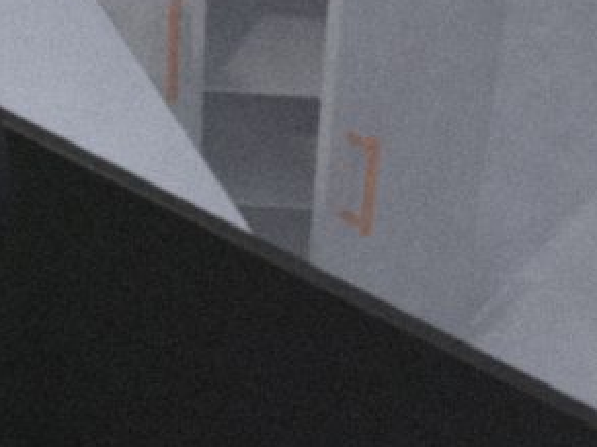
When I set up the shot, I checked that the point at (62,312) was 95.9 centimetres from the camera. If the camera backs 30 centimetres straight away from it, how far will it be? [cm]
125.9 centimetres
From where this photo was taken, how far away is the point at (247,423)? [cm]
92.4 centimetres
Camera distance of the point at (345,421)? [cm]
88.7 centimetres
